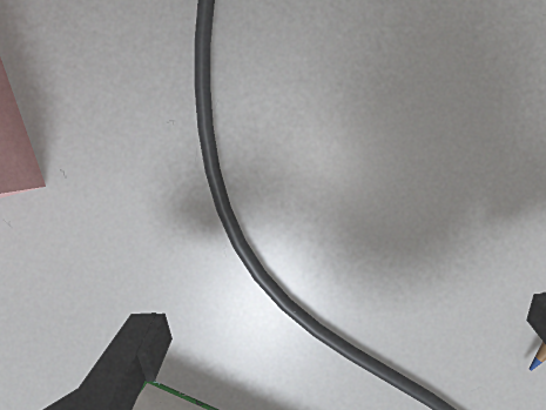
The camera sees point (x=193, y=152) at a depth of 13.8 cm.
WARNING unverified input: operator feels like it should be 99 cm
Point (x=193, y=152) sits 13.8 cm from the camera.
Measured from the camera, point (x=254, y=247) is 14.2 cm away.
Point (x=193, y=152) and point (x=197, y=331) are 7.4 cm apart.
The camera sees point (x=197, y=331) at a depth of 15.1 cm.
